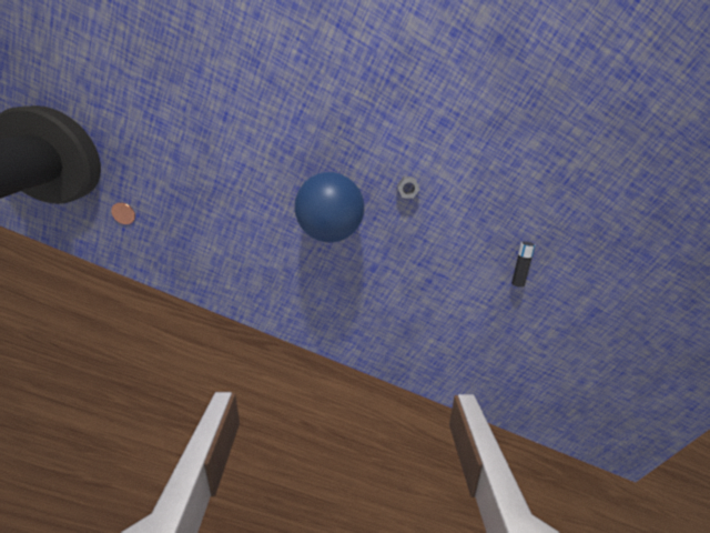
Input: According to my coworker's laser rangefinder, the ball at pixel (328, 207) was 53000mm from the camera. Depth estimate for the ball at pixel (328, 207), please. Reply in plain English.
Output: 53000mm can't be right. It looks like about 318mm.
